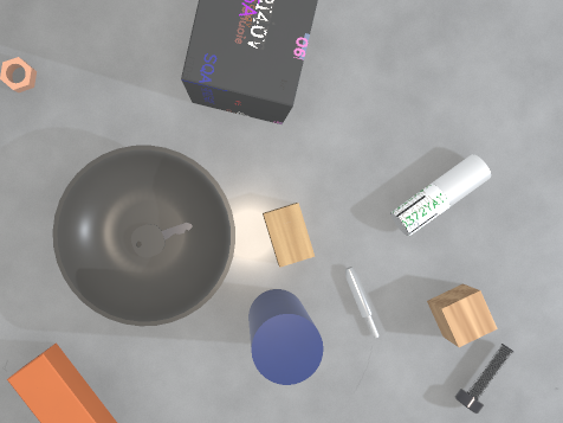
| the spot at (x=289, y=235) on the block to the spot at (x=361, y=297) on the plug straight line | 70 mm |
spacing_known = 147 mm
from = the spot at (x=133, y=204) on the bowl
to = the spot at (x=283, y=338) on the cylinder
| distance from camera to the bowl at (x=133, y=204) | 381 mm |
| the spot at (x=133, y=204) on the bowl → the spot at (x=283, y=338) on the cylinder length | 147 mm |
